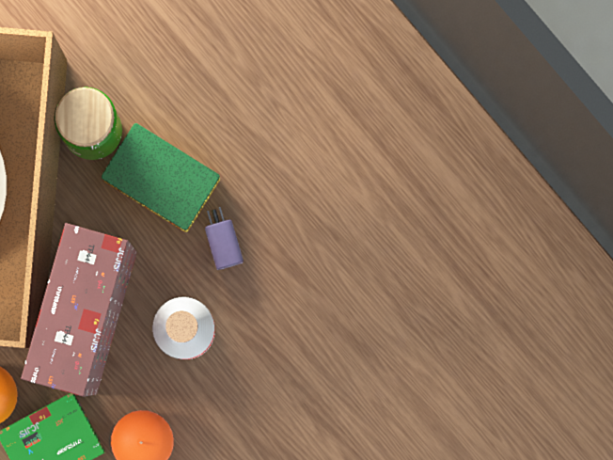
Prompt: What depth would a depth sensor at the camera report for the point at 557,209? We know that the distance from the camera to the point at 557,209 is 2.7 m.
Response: 2.7 m

